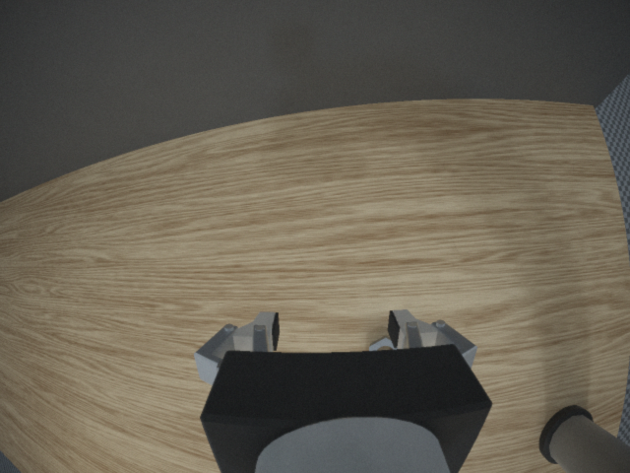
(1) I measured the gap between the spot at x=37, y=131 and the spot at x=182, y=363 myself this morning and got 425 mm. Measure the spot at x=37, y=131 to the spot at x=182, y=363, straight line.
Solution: 425 mm
